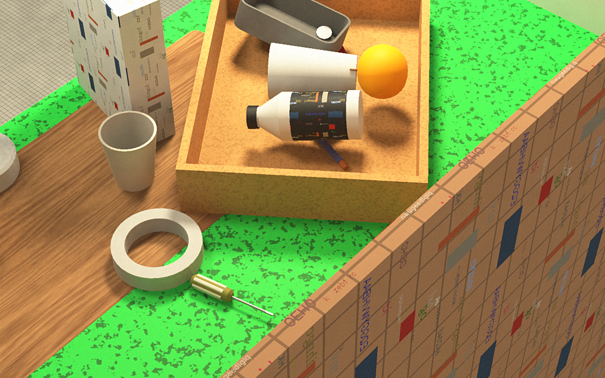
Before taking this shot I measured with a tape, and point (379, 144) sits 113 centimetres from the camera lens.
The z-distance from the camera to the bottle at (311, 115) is 108 centimetres.
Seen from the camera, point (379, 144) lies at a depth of 113 centimetres.
